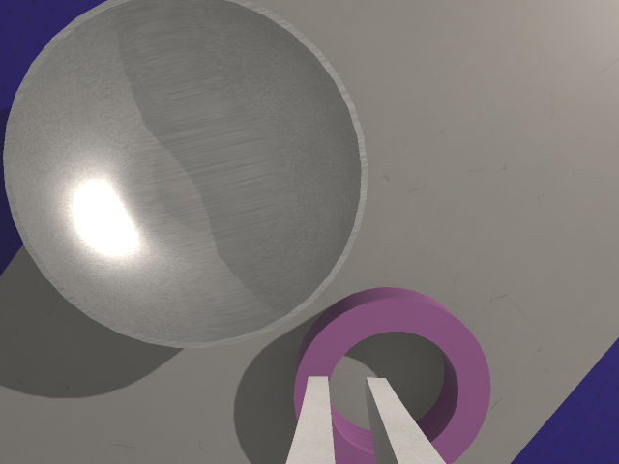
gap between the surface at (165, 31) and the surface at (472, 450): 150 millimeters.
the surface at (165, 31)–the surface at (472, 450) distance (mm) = 150
